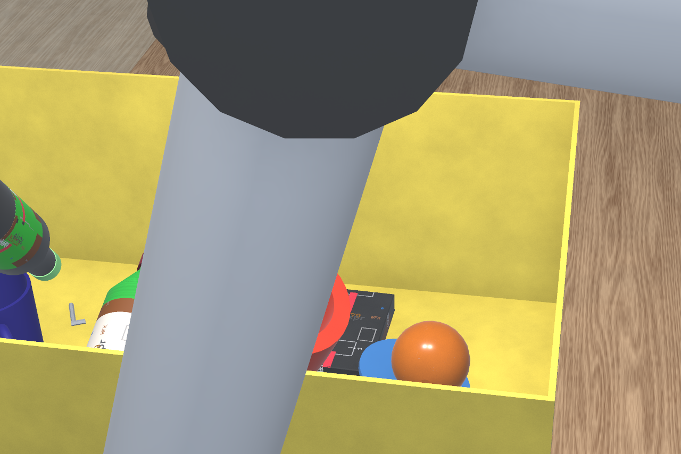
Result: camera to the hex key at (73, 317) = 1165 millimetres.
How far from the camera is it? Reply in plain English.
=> 1165 millimetres from the camera.
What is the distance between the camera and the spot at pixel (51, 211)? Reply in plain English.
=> Depth: 1229 millimetres.
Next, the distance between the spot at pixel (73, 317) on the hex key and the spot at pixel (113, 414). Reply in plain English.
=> It comes to 614 millimetres.
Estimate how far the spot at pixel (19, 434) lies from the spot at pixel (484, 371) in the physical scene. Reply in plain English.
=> I get 432 millimetres.
